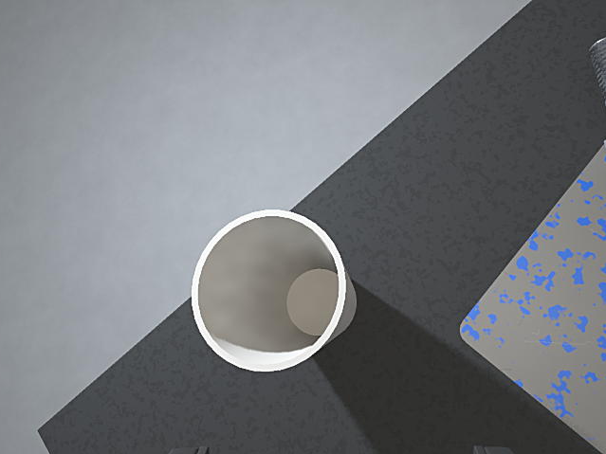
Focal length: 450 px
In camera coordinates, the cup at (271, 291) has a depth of 289 mm.
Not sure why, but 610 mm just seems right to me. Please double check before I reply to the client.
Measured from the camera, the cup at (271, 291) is 289 mm away.
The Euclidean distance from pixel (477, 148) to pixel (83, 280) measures 1007 mm.
